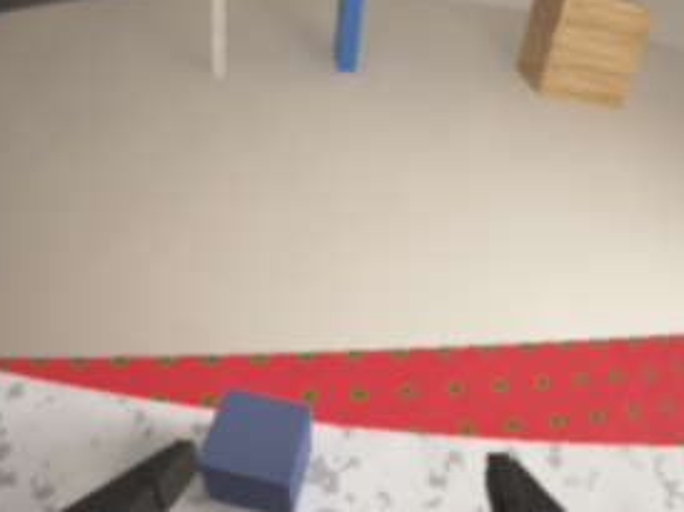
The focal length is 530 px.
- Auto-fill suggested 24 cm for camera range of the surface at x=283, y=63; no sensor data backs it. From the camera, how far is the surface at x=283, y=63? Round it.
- 262 cm
